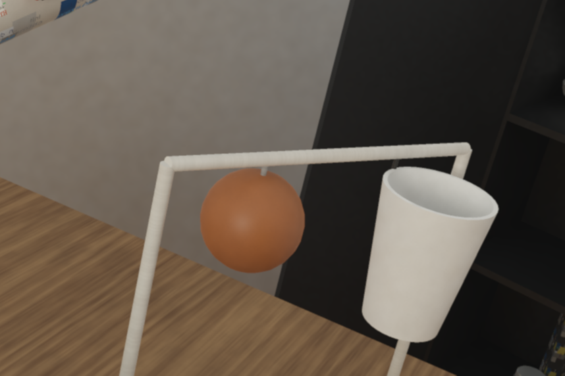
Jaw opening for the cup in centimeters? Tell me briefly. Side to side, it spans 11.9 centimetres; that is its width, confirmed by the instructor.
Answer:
11.9 centimetres
